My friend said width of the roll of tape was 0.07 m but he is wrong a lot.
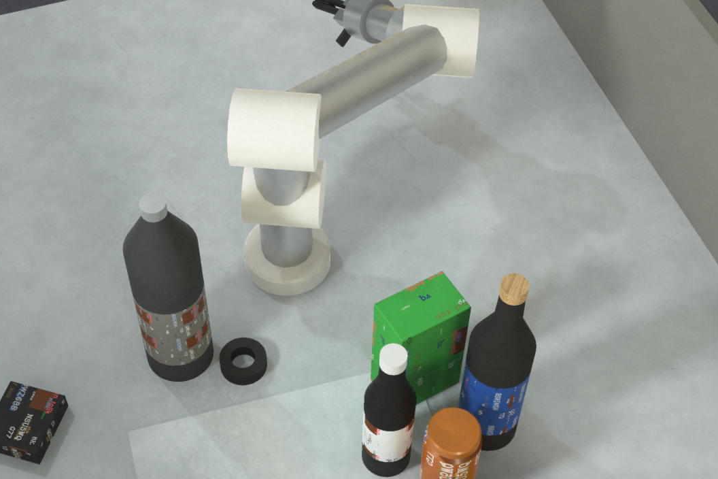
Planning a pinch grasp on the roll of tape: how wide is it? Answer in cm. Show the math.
Depth ≈ 154.7 cm
Edge pixels: (219, 361), (266, 361)
Apparent size = 266 - 219 = 47 px
Focal length ≈ 1200 px
Actual size = depth * apparent size / focal length = 154.7 * 47 / 1200 = 6.1 cm
